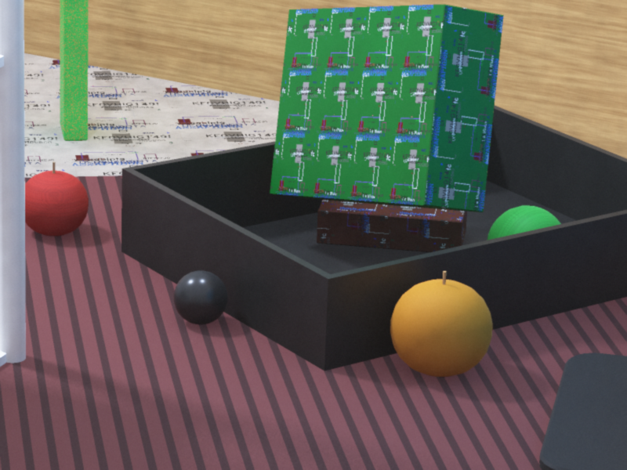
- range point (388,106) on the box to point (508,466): 0.38 metres.
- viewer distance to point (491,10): 5.06 metres.
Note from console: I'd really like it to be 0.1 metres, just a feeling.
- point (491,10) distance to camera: 5.06 metres.
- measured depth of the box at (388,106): 1.92 metres.
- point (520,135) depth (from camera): 2.2 metres.
